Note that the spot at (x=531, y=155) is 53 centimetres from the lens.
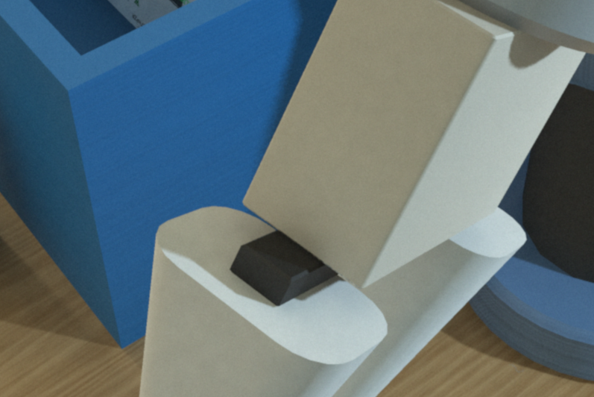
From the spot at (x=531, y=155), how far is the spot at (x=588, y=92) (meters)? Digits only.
0.078
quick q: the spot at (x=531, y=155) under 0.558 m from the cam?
yes
